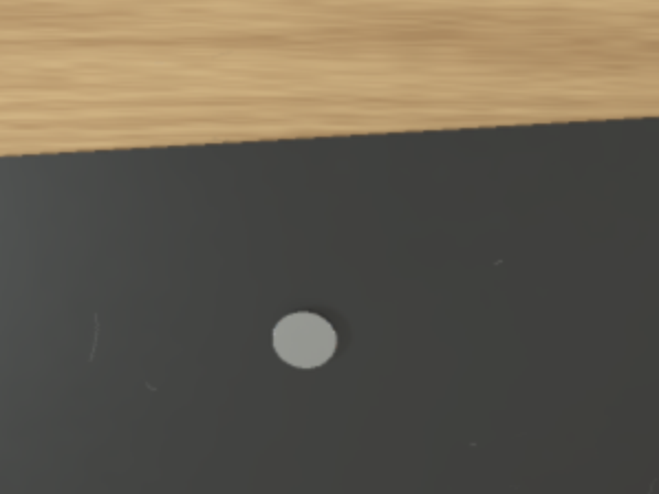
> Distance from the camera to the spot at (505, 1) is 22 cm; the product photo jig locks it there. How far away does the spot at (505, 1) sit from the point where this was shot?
22 cm
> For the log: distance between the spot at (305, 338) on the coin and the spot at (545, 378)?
7.7 cm
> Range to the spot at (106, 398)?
27.8 cm
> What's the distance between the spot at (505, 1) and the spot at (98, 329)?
15.7 cm
